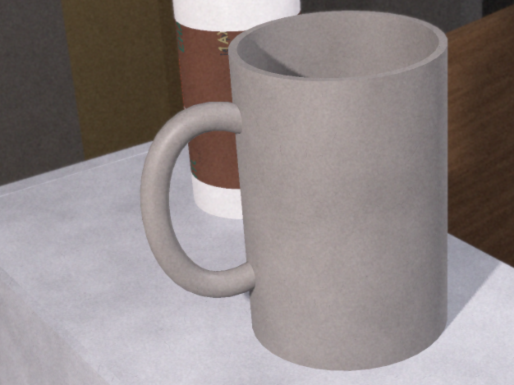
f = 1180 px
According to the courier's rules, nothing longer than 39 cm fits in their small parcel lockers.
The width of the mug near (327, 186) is 11 cm.
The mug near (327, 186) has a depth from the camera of 39 cm.
